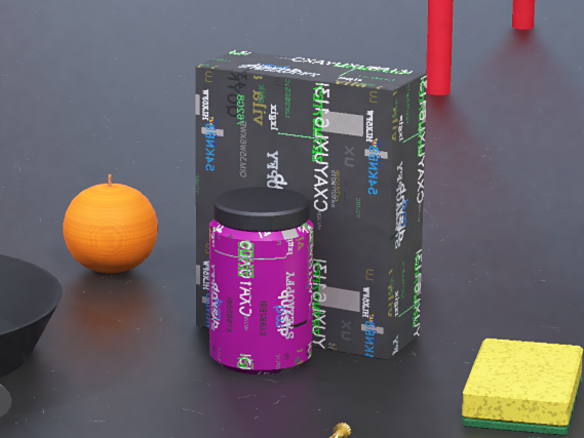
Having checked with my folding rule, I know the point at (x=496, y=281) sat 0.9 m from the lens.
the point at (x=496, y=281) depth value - 0.9 m.
